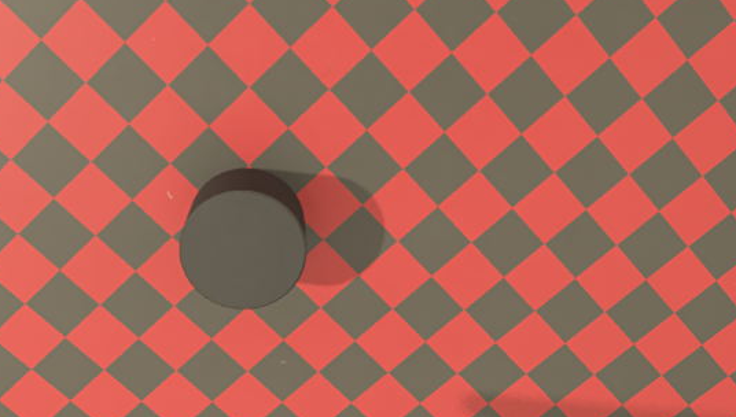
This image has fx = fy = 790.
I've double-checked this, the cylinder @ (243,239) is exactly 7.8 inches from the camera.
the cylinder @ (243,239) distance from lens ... 7.8 inches.
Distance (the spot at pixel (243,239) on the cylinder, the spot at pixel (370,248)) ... 1.7 inches.
